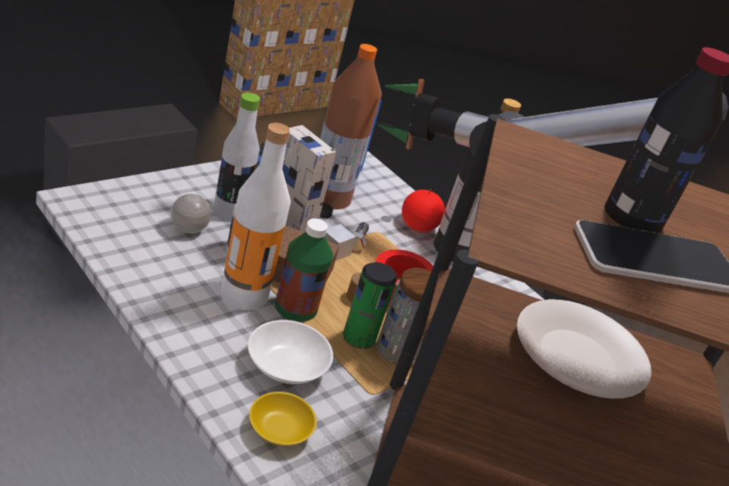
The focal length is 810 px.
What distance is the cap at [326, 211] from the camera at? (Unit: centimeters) About 150.4 centimeters from the camera.
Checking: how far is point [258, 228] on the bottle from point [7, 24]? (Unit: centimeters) 297 centimeters
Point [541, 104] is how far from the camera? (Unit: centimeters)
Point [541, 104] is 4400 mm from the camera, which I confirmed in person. No need to estimate: it's 440 centimeters.
